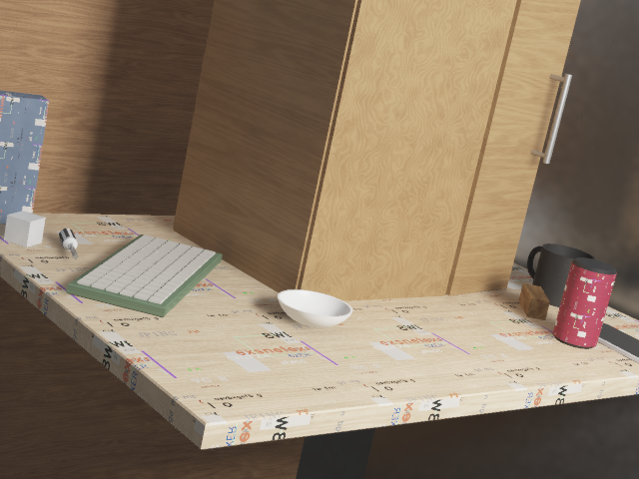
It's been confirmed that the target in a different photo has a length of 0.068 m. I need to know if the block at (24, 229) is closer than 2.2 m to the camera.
Yes.
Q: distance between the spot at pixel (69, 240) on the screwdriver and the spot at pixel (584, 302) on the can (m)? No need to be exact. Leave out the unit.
0.7
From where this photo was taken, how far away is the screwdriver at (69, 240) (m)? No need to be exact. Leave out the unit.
1.7
